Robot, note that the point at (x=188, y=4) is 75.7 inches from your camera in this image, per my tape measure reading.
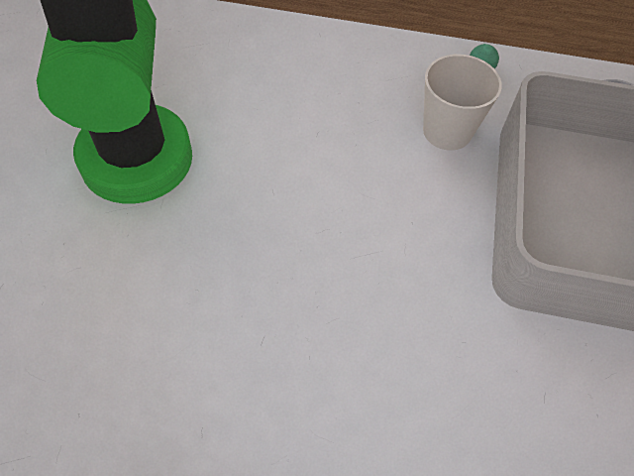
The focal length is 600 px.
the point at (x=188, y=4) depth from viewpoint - 75.7 inches
